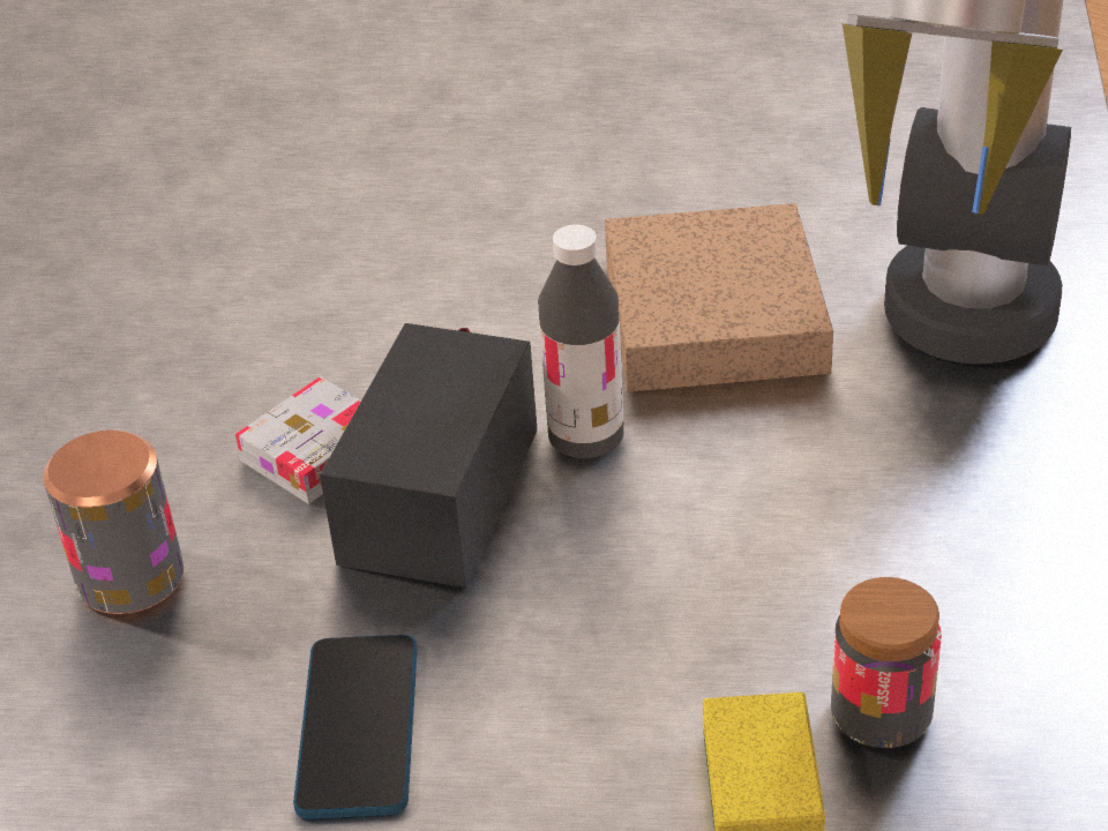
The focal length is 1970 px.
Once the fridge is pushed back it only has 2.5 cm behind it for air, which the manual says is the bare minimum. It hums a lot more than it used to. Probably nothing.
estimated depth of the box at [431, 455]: 133.8 cm
